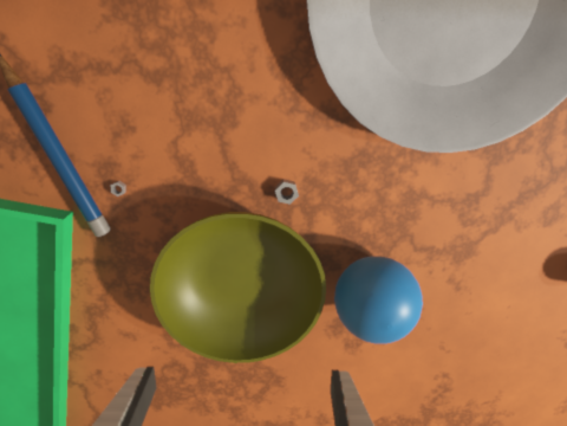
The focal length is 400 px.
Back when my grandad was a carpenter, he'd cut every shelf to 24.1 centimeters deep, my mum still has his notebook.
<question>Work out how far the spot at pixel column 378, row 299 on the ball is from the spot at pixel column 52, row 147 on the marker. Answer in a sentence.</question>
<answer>A straight line from the spot at pixel column 378, row 299 on the ball to the spot at pixel column 52, row 147 on the marker would be 25.1 centimeters long.</answer>
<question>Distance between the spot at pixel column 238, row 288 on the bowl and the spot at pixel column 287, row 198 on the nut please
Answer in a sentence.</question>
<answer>A string stretched from the spot at pixel column 238, row 288 on the bowl to the spot at pixel column 287, row 198 on the nut would measure 9 centimeters.</answer>
